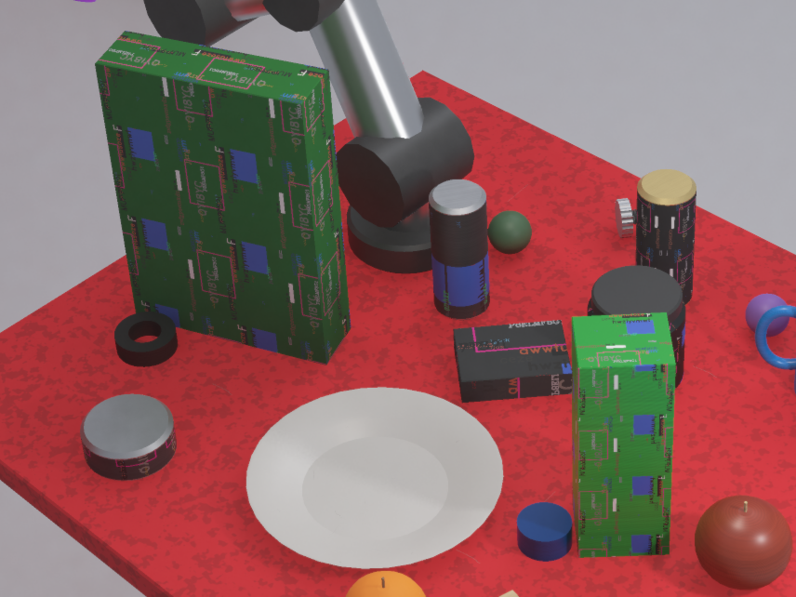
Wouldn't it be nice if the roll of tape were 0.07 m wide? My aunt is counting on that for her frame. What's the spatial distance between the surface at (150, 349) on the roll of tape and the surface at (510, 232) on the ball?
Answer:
0.37 m
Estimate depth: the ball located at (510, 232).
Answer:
The camera is 2.12 m from the ball located at (510, 232).
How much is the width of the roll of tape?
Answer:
Something like 0.06 m.
